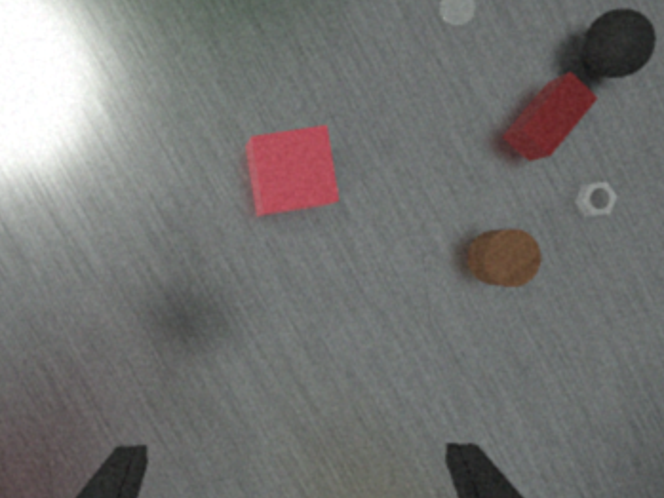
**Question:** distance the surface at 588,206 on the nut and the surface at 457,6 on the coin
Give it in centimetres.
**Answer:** 14.5cm

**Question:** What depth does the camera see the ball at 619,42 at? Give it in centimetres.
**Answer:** 48.1cm

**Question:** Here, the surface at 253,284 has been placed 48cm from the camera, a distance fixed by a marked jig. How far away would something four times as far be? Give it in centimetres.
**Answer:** 192cm

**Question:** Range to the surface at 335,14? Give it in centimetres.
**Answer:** 48.9cm

